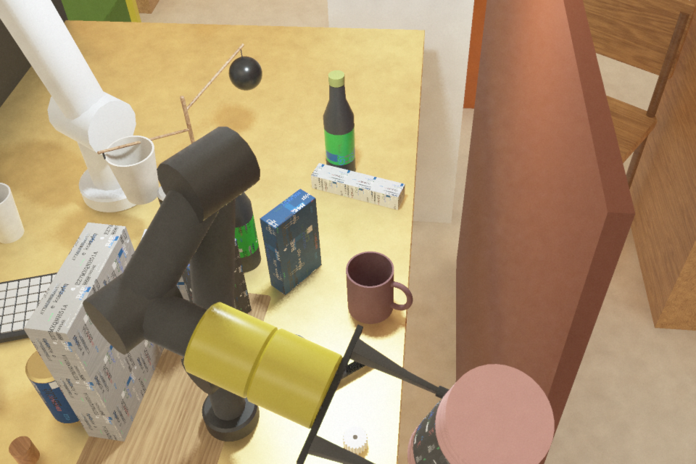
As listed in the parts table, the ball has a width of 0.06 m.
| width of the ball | 0.06 m |
